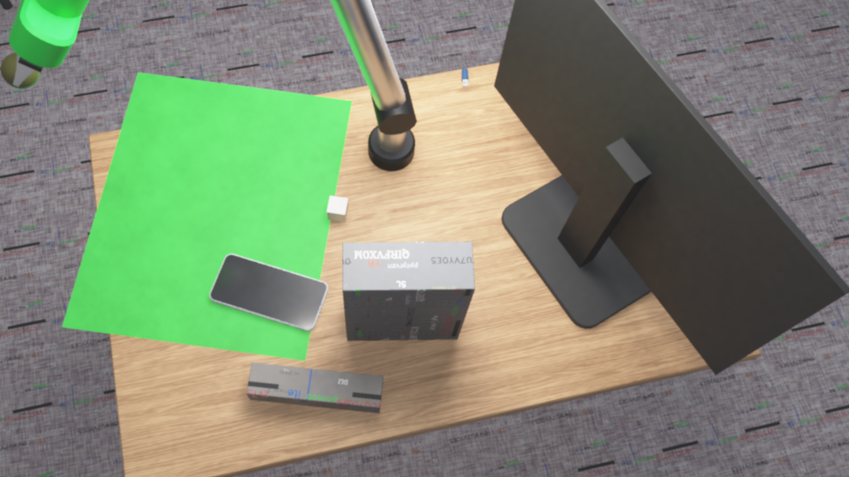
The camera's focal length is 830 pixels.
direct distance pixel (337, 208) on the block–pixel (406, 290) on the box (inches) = 11
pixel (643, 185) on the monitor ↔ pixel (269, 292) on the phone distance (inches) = 20.8
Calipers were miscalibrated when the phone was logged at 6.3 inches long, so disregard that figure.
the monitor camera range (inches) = 38.6
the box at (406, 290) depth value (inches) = 38
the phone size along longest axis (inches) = 6.2
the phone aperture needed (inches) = 2.9
